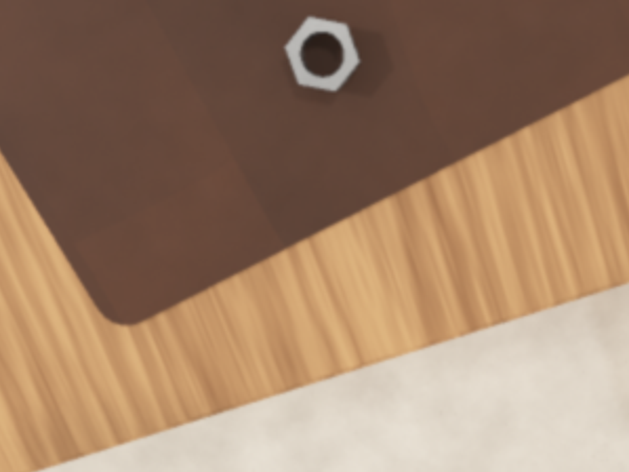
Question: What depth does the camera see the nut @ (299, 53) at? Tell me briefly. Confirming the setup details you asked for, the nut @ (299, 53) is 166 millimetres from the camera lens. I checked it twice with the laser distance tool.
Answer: The depth of the nut @ (299, 53) is 166 millimetres.

